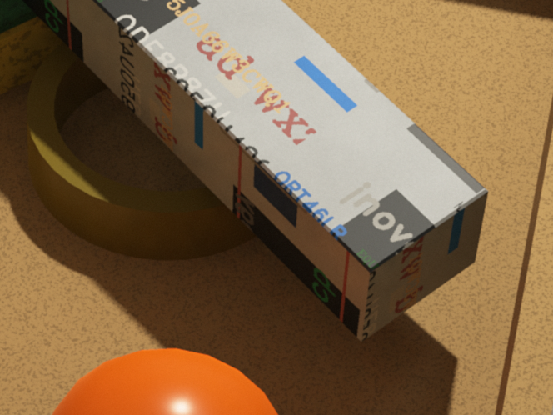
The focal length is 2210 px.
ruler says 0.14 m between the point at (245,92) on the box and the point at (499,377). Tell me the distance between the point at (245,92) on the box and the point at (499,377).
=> 0.14 m
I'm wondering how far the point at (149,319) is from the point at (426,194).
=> 0.12 m
